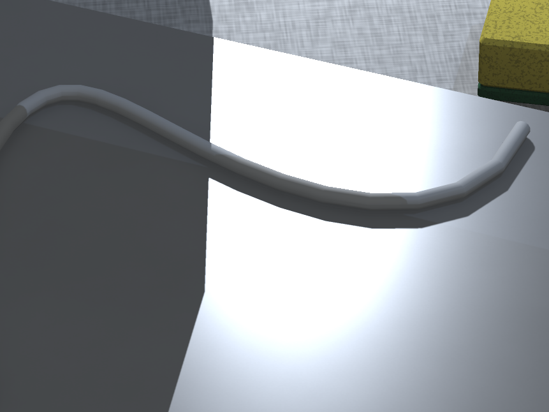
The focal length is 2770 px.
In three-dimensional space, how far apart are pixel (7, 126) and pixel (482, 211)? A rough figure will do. 20 cm
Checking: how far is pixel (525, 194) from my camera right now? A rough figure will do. 111 cm
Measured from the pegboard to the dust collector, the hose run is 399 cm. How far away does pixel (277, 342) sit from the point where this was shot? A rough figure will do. 103 cm
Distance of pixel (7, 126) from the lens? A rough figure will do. 114 cm
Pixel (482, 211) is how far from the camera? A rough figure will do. 110 cm
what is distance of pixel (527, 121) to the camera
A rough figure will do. 115 cm
